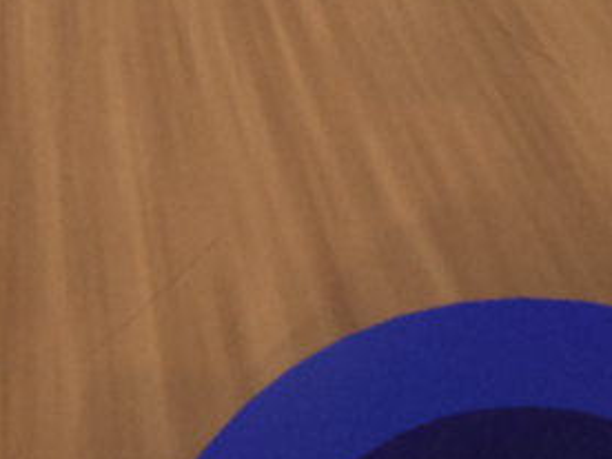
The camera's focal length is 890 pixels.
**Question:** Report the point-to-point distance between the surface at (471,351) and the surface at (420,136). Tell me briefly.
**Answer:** Roughly 3 in in a straight line.

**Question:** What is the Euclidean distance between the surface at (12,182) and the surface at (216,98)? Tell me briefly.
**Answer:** Estimated: 2.2 in.

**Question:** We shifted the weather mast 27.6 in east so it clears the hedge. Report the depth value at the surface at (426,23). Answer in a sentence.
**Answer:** The surface at (426,23) sits about 9.2 in away.

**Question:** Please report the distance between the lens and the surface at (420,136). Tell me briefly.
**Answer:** 8.2 in from the camera.

